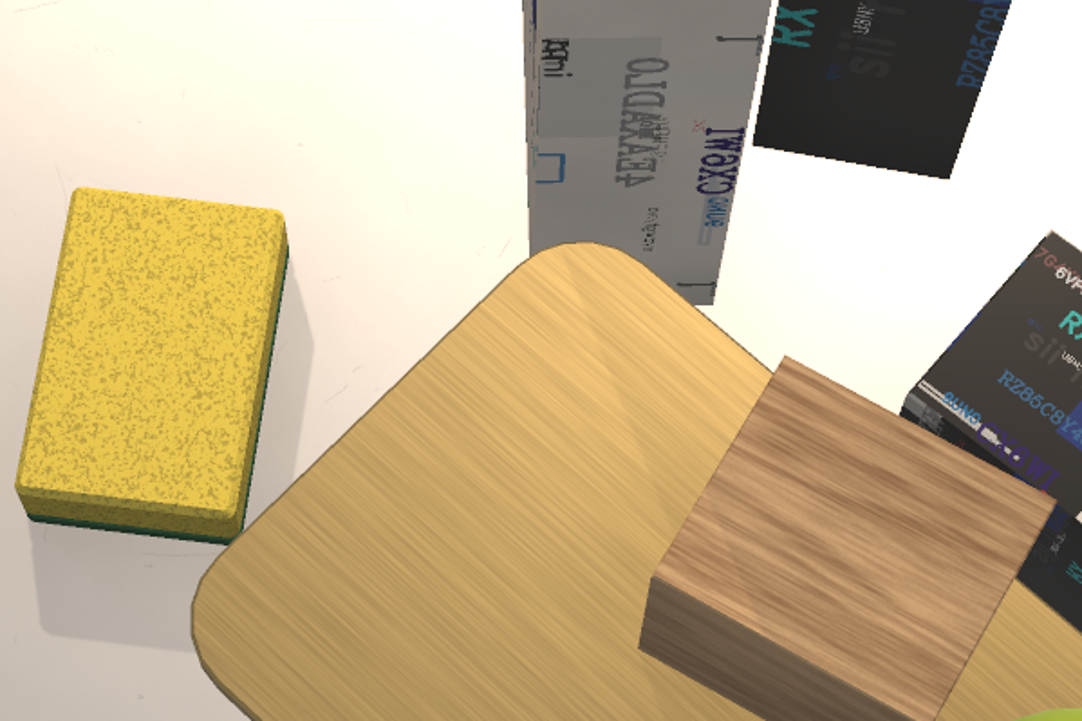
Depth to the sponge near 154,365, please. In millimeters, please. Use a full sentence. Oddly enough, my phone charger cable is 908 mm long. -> The sponge near 154,365 sits 773 mm from the camera.
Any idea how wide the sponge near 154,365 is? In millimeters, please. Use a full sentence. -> Width-wise, the sponge near 154,365 comes in at 63 mm.
